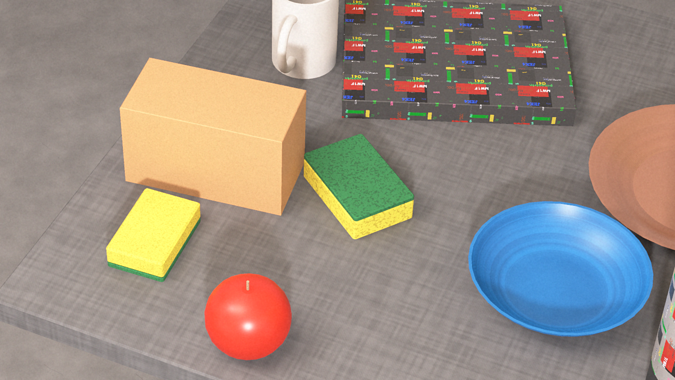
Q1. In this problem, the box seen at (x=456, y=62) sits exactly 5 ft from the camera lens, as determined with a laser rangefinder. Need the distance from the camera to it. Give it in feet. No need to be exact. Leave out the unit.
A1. 5

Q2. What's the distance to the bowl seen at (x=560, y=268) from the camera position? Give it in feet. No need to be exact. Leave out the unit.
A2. 4

